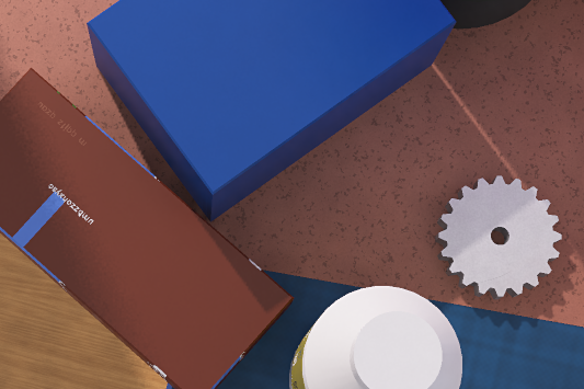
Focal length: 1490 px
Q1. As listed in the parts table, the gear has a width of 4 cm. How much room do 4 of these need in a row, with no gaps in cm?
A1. 16 cm

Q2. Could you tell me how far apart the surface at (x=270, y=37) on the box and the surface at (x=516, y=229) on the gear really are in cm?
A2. roughly 11.8 cm

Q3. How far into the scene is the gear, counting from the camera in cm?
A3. roughly 54.4 cm

